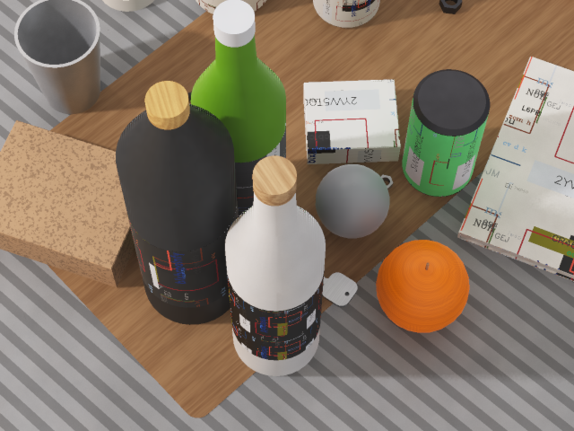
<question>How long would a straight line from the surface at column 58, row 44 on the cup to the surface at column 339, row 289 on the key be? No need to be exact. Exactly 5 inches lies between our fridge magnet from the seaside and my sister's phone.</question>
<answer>14 inches.</answer>
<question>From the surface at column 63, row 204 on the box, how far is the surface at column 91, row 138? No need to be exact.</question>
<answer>4 inches.</answer>
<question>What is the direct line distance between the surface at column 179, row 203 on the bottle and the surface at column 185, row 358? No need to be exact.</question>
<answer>9 inches.</answer>
